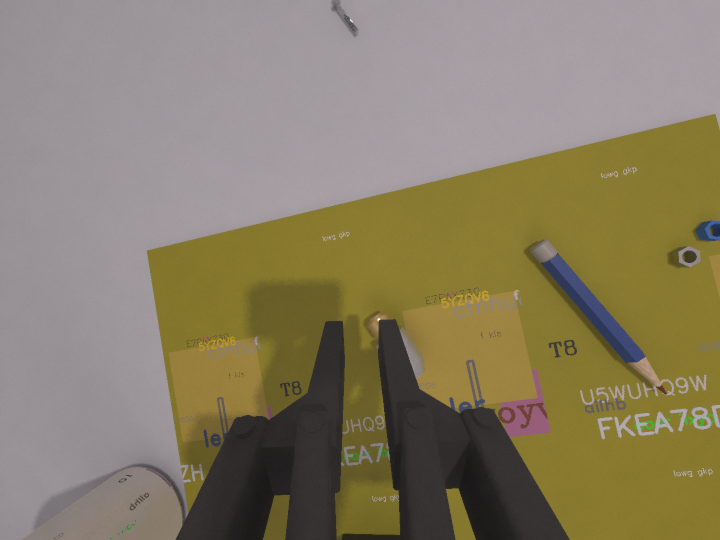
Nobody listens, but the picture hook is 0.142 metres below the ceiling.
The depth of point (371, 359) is 0.174 metres.
